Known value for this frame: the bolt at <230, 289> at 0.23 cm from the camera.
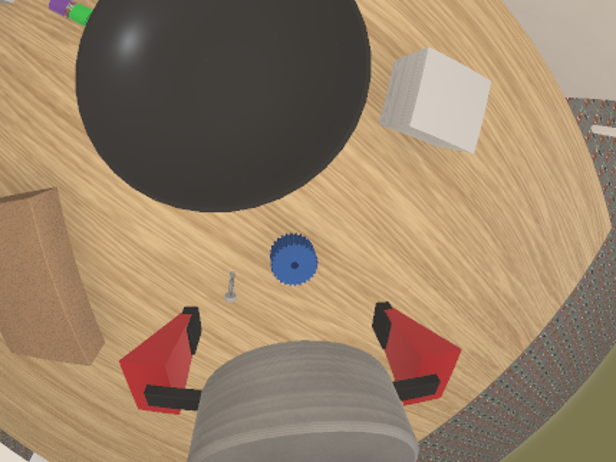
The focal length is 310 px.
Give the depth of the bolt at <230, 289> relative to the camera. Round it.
About 0.23 meters, going by the photo. Is 0.23 cm a typo?
